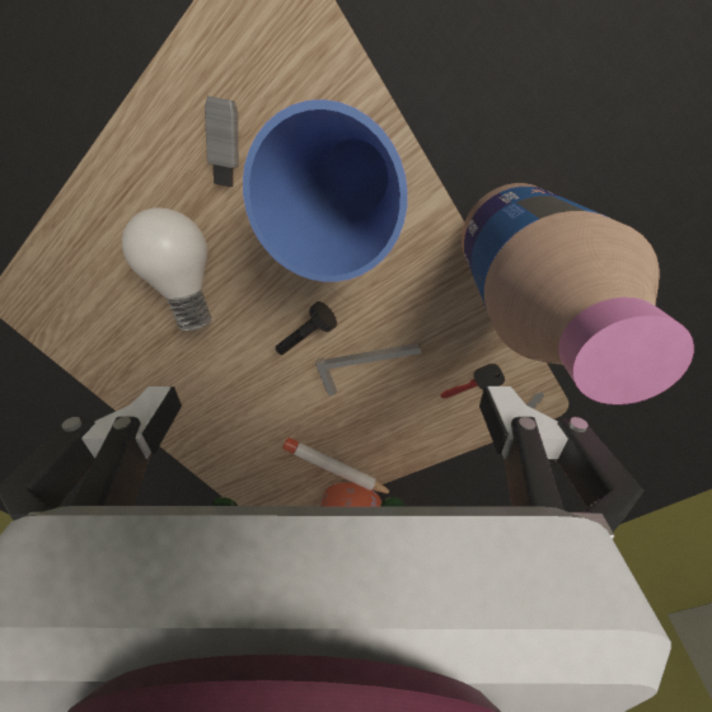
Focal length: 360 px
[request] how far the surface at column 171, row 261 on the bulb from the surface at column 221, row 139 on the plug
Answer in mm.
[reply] roughly 82 mm
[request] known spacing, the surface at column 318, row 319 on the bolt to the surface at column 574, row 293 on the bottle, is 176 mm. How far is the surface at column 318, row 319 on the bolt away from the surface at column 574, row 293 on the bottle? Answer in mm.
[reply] 176 mm
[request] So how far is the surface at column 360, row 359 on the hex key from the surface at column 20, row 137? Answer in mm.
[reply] roughly 283 mm
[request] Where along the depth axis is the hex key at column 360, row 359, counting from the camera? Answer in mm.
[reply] roughly 293 mm
